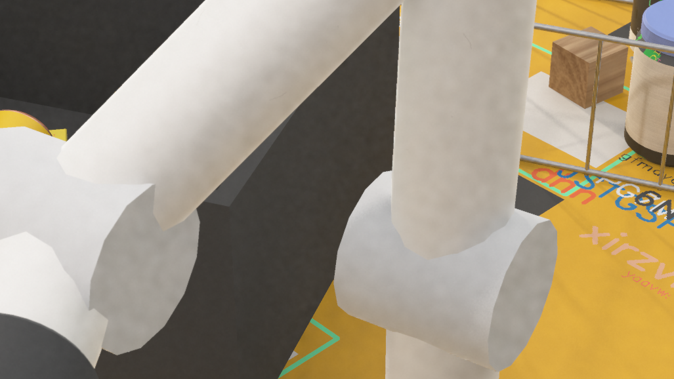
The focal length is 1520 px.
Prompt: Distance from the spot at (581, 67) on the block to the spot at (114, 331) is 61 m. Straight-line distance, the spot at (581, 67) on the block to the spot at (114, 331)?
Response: I think there's been a mix-up: it looks like 61 cm, not 61 m.

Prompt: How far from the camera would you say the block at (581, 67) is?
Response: 117 cm

